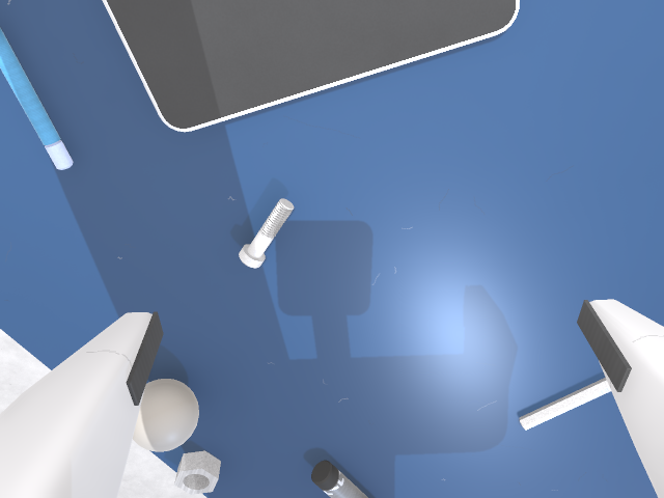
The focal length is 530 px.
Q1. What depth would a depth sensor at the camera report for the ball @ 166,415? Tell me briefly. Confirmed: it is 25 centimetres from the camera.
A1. Measured from the camera, the ball @ 166,415 is 25 centimetres away.

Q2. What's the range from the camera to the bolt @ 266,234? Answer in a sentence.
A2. In camera coordinates, the bolt @ 266,234 has a depth of 22.3 centimetres.

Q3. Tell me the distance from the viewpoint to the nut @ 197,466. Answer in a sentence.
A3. Along the camera's viewing axis, the nut @ 197,466 is 30.1 centimetres out.

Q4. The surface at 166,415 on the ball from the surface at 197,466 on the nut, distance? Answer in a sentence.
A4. In the real scene, the surface at 166,415 on the ball and the surface at 197,466 on the nut are separated by 6.8 centimetres, point to point.

